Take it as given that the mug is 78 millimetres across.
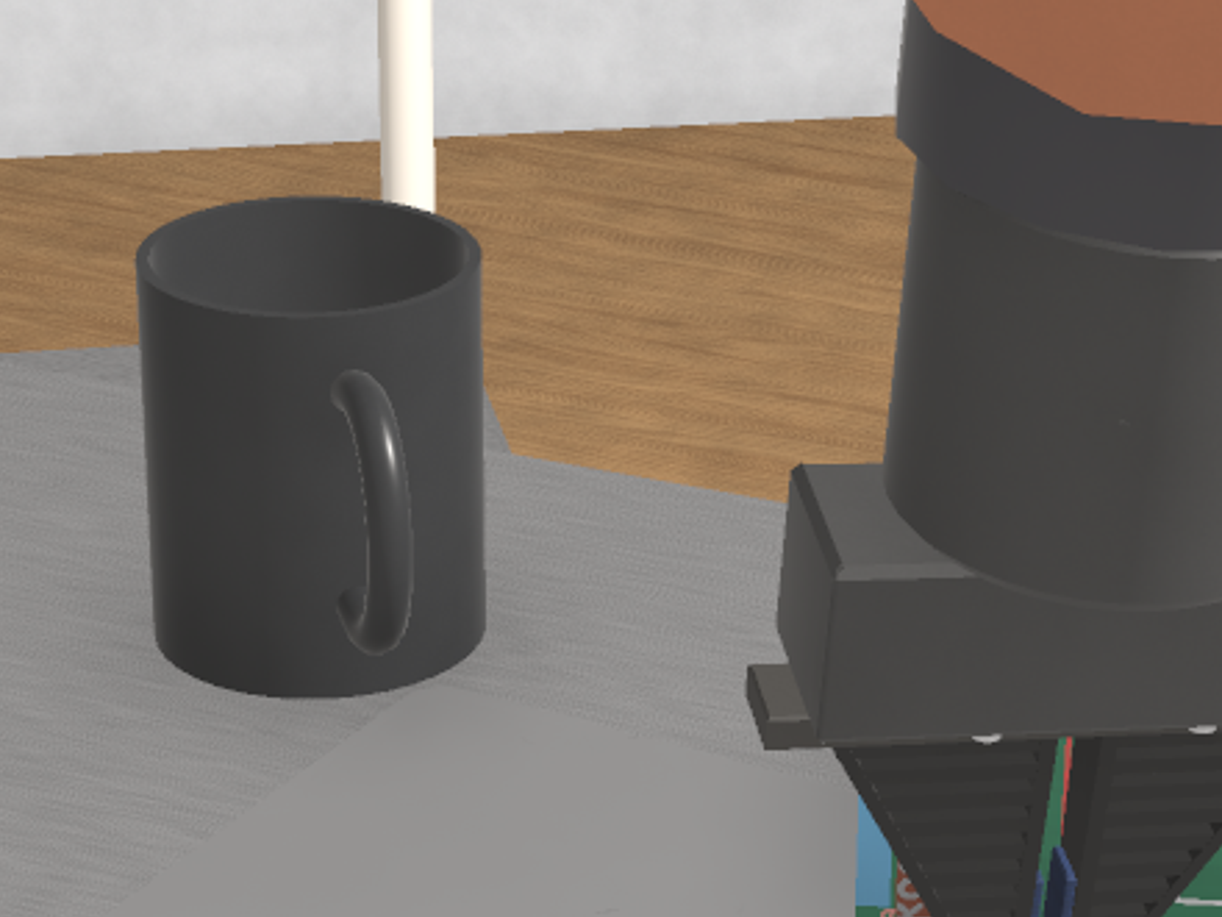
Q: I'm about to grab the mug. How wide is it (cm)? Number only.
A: 7.8
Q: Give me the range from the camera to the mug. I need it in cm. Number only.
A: 94.6
